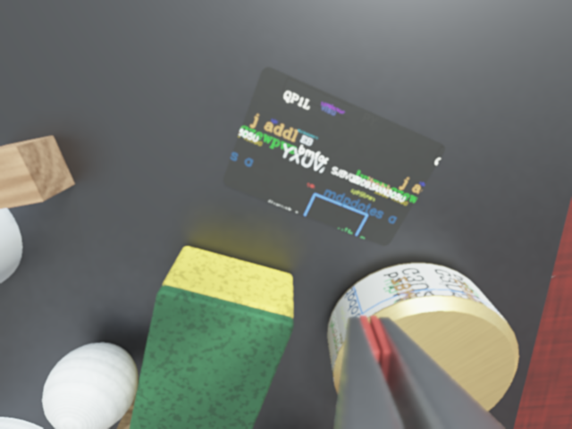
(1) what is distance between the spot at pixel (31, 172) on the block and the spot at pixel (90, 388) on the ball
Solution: 4 inches
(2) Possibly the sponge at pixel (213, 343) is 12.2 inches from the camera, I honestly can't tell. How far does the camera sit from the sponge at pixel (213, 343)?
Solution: 5.7 inches
